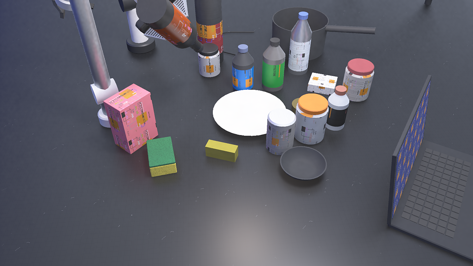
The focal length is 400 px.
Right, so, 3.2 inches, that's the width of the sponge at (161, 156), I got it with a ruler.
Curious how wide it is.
3.2 inches
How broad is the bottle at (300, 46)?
roughly 3.2 inches
